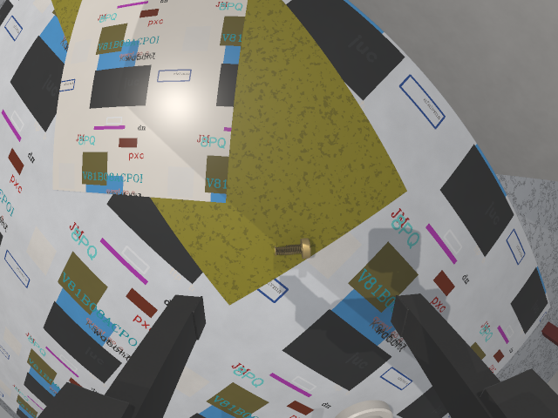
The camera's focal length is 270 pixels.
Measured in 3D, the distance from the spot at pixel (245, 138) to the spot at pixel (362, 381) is 327 millimeters.
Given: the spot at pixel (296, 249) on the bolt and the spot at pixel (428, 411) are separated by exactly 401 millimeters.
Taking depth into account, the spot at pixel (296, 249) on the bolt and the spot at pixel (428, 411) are 401 millimeters apart.
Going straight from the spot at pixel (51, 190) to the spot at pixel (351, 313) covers 376 millimeters.
